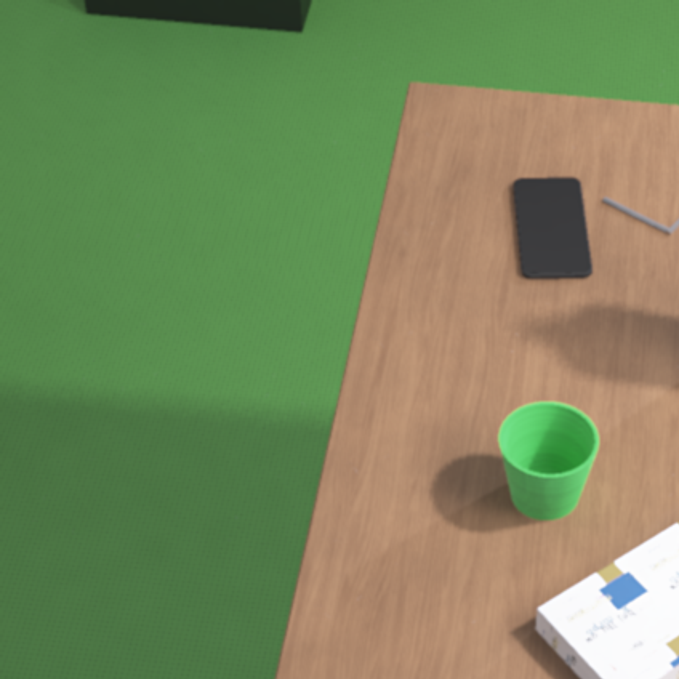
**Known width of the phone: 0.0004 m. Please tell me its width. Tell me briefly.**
About 0.07 m, going by the photo. Is 0.0004 m a typo?

